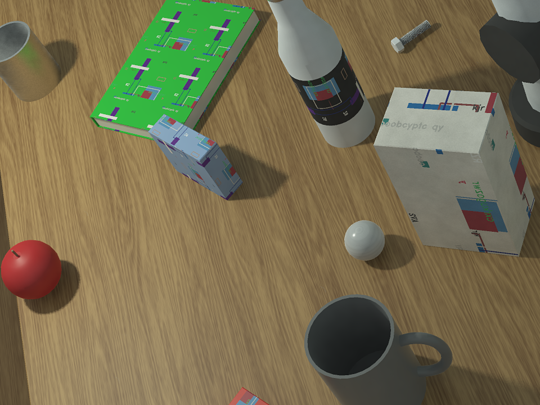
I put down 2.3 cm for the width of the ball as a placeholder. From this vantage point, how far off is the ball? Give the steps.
True size ≈ 3.9 cm
Endpoints: (344, 240), (384, 240)
Size in pixels = 384 − 344 = 40 px
Focal length ≈ 1170 px
Depth = focal length × true size / size in pixels = 1170 × 3.9 / 40 = 114.1 cm
